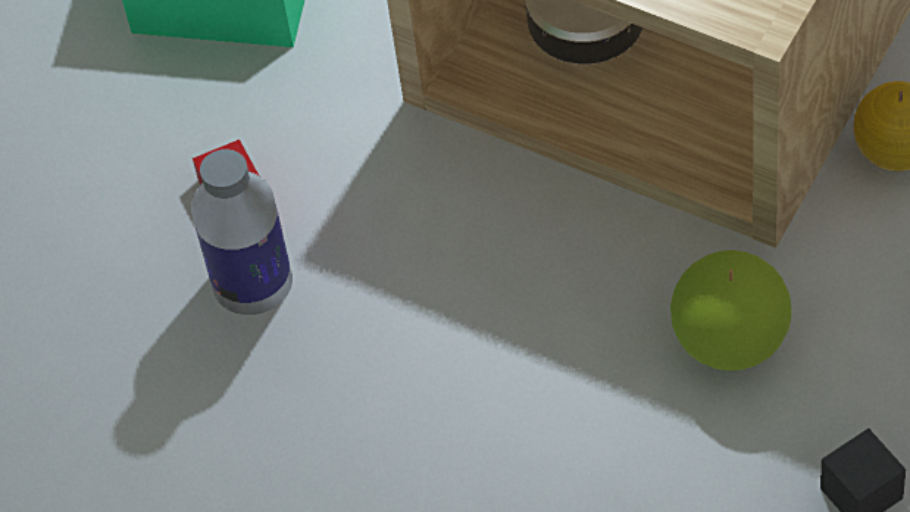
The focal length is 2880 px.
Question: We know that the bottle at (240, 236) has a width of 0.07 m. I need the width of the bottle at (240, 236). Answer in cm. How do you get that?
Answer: Actual size ≈ 7.0 cm (your figure)
Answer: 7.0 cm
